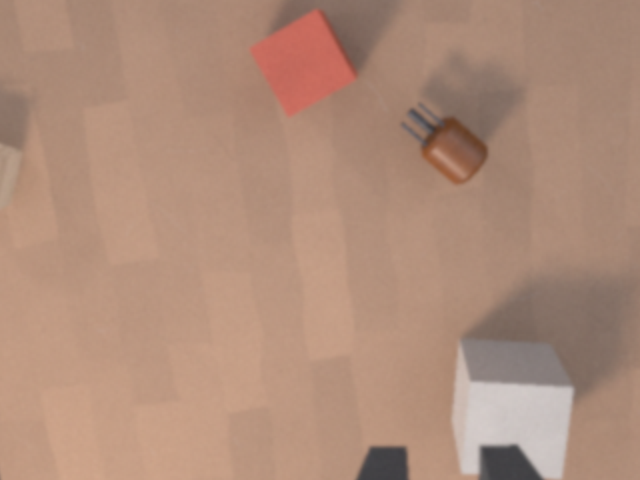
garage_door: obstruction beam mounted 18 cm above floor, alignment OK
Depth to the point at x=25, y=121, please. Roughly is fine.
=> 39 cm
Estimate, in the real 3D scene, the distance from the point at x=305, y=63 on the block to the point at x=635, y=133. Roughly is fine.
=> 17 cm
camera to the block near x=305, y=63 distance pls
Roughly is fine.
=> 33 cm
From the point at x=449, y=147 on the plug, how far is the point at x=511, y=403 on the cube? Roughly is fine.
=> 13 cm
